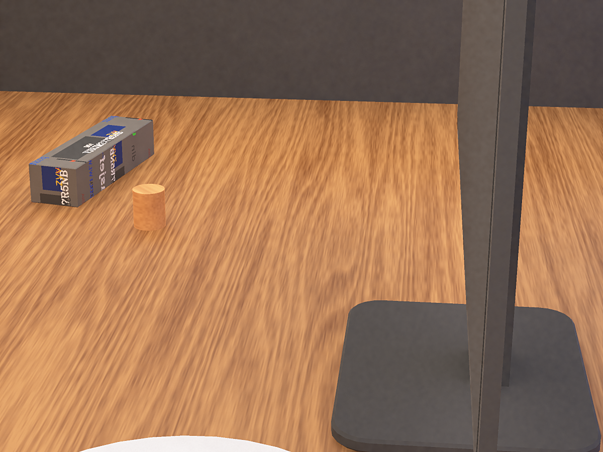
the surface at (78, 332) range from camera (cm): 96.6
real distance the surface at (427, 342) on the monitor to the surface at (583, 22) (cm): 74.2
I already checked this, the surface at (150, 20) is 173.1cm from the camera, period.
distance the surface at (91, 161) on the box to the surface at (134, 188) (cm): 9.9
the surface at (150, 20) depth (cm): 173.1
